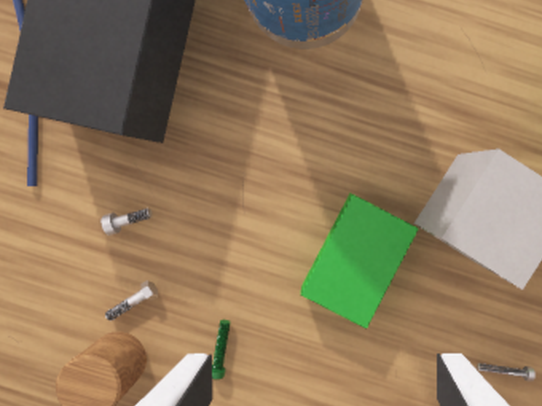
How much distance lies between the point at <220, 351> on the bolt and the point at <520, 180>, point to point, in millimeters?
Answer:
175 mm
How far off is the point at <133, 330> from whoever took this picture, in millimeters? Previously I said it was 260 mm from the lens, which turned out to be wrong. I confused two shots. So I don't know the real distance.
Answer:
268 mm
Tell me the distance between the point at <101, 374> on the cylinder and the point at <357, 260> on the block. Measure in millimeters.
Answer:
134 mm
